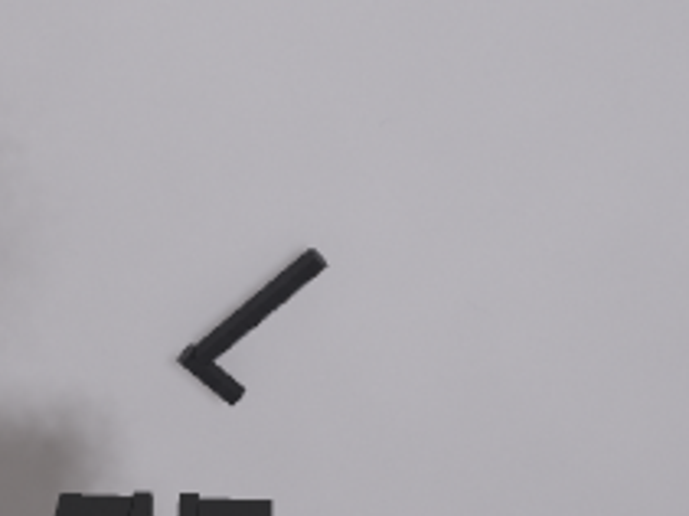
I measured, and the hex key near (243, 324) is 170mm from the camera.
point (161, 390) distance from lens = 180mm
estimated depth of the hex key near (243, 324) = 170mm
